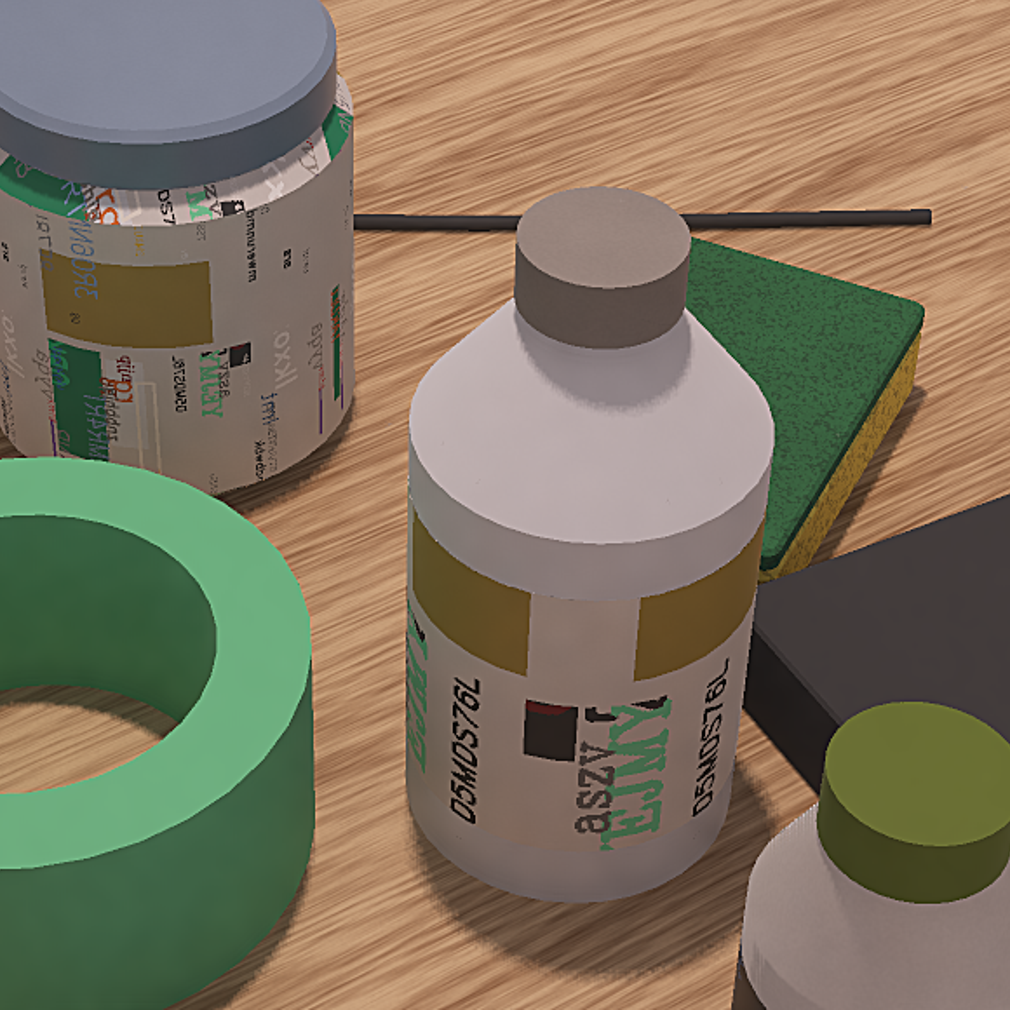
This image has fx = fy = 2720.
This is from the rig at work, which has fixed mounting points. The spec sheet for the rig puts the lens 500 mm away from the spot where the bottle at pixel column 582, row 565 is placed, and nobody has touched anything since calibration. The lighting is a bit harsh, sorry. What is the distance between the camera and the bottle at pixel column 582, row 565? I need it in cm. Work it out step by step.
Depth = 50.0 cm (your figure)
So the depth is 50.0 cm.
